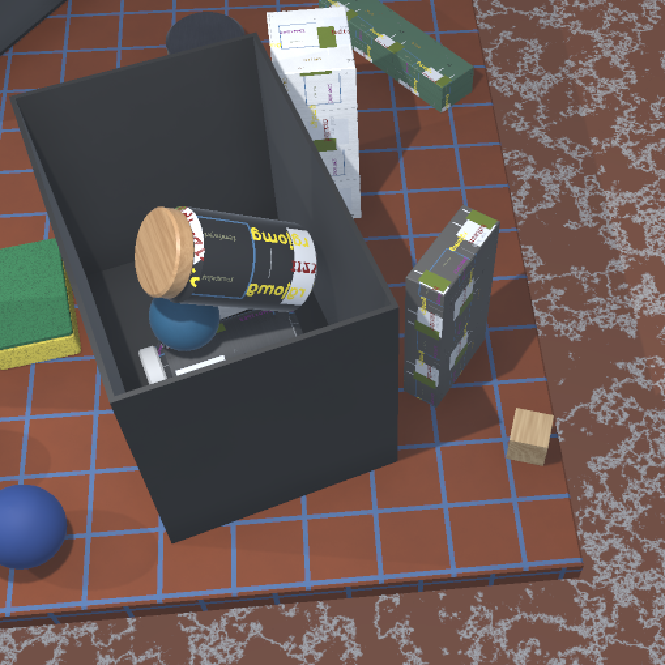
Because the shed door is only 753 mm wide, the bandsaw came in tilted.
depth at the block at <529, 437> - 877 mm
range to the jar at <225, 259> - 783 mm
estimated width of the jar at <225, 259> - 72 mm
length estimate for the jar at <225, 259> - 140 mm
